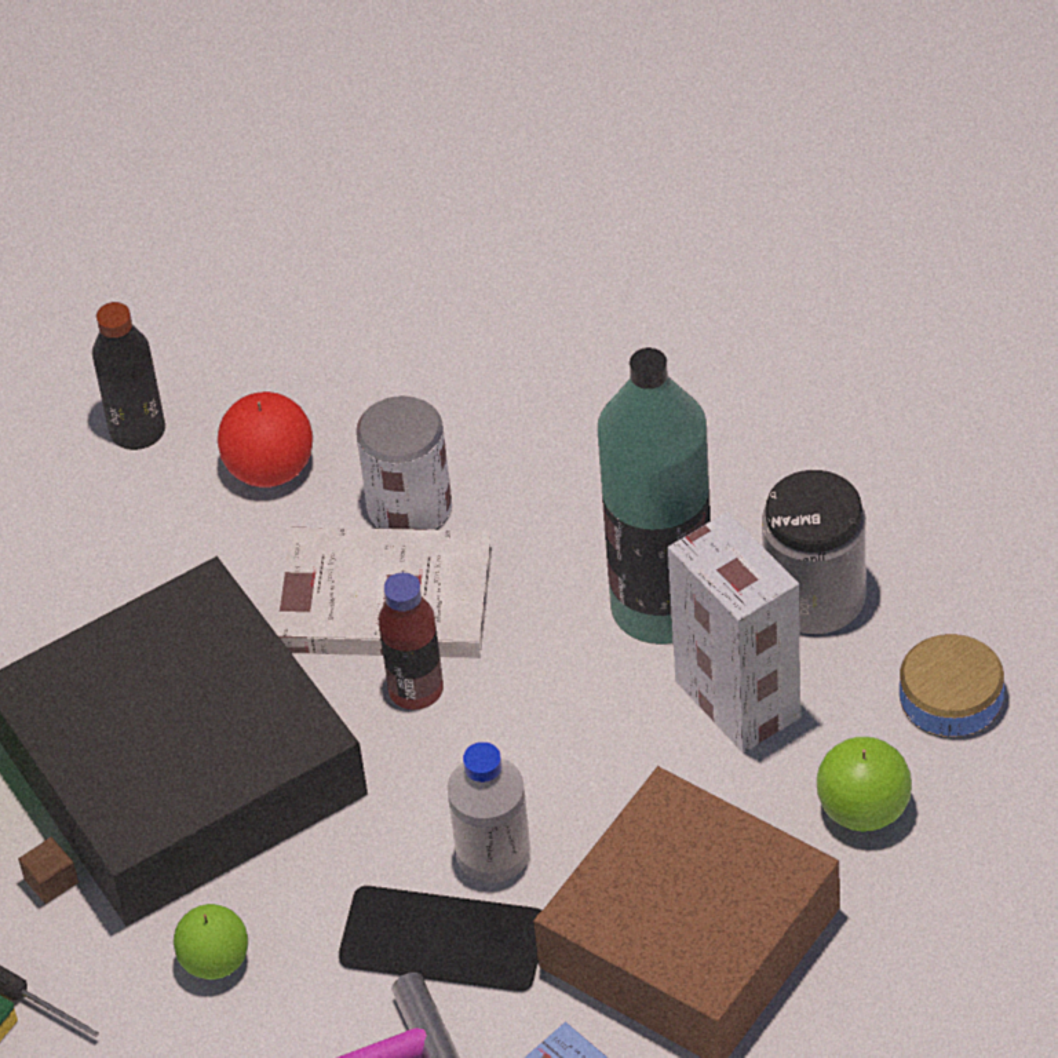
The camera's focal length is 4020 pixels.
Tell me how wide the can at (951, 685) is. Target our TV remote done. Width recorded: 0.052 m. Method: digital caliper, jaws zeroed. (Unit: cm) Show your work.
Depth ≈ 327.1 cm
Opposite edges: (900, 685), (1003, 685)
Apparent size = 1003 − 900 = 103 px
True size = depth × apparent size / focal length = 327.1 × 103 / 4020 = 8.4 cm
